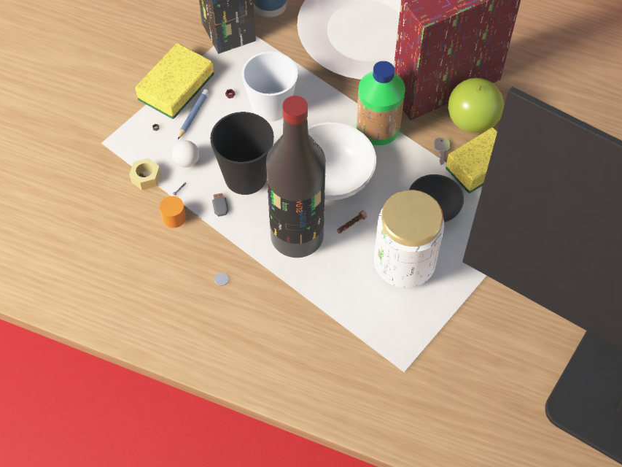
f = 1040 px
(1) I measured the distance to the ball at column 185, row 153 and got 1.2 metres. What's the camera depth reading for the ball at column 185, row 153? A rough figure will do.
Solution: 1.2 metres.
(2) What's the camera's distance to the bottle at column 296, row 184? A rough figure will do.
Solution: 1 metre.
